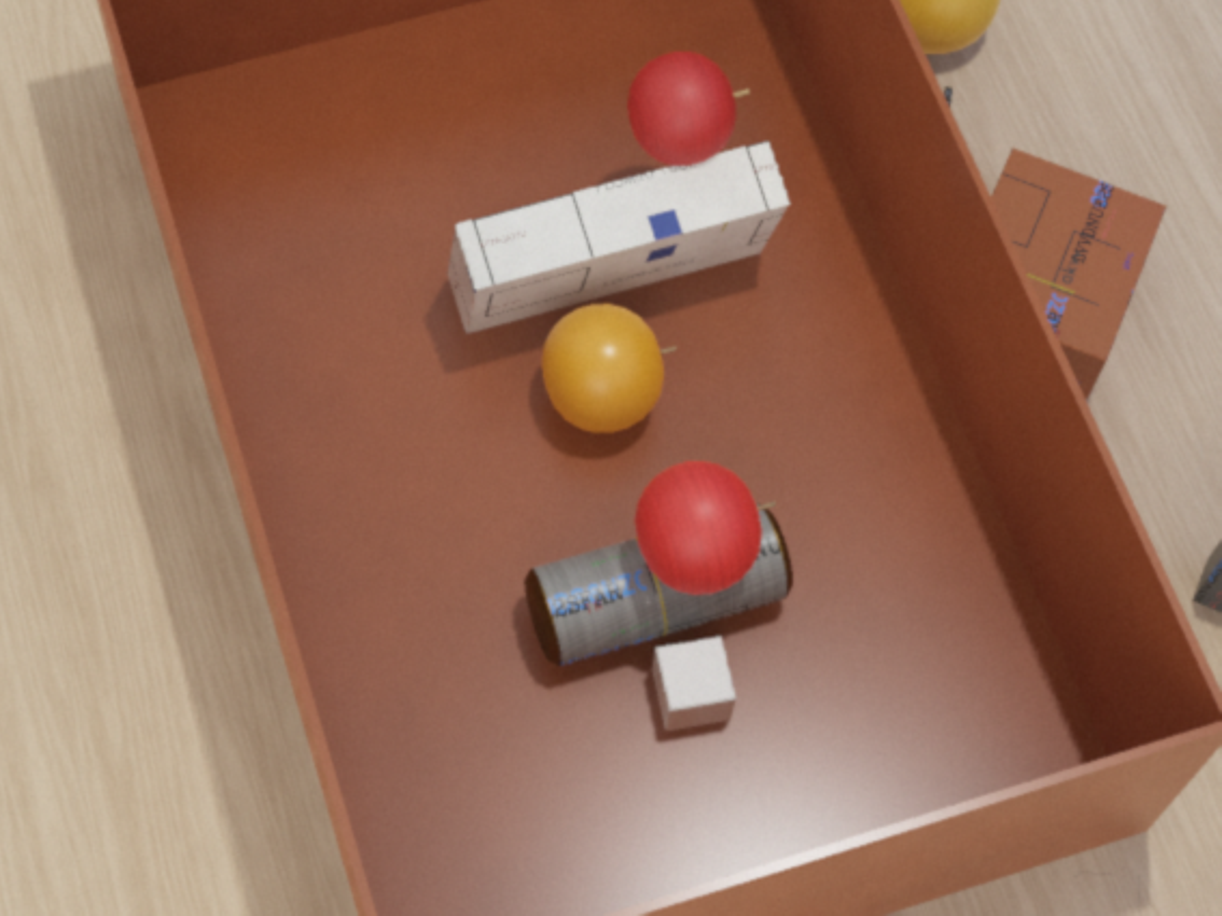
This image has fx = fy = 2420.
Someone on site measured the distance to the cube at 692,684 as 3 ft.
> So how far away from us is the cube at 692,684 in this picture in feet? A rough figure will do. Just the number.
3
